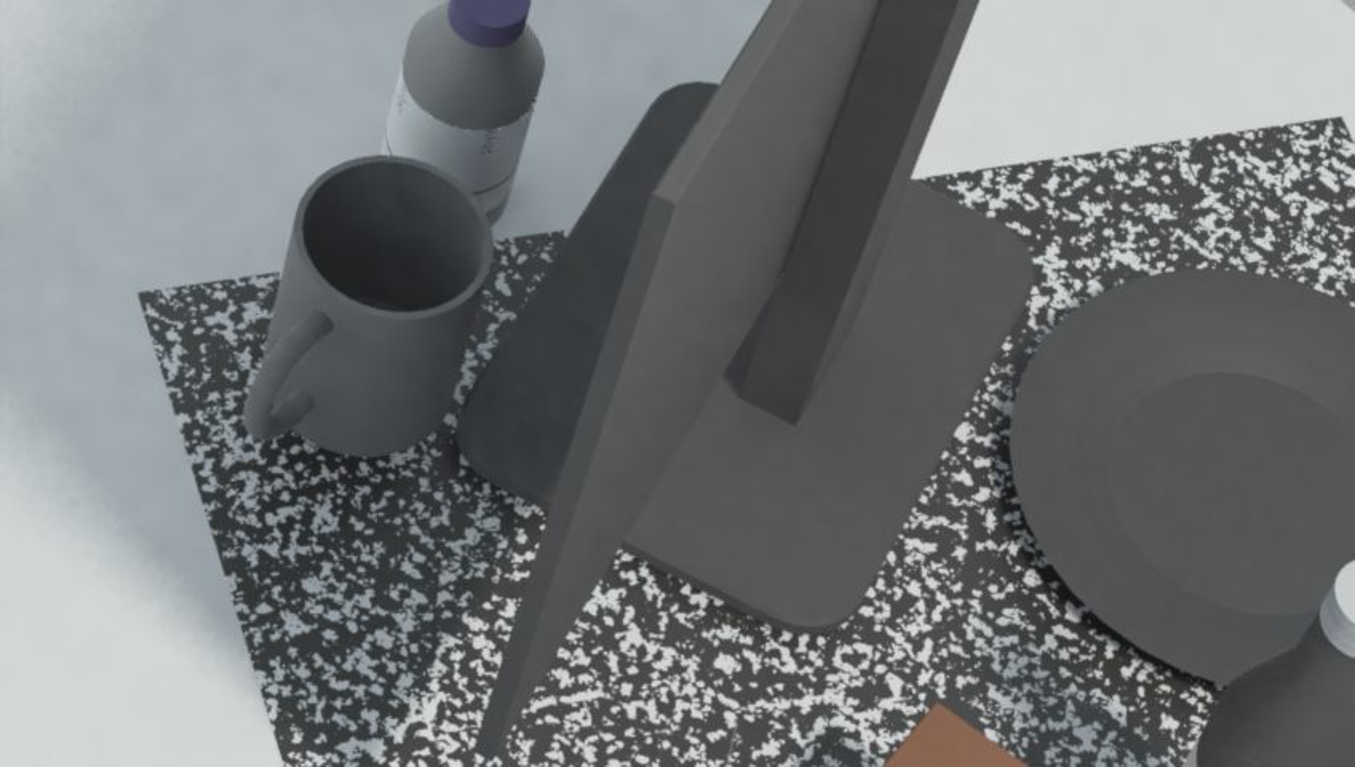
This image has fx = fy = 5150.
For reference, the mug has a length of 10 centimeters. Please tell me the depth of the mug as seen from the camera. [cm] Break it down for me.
Real size = 10.0 cm (as stated)
Edge pixels: (336, 452), (414, 160)
Apparent size = √((414 - 336)² + (452 - 160)²) = 302 px
Depth = focal length · real size / apparent size = 5150 · 10.0 / 302 = 170.5 cm
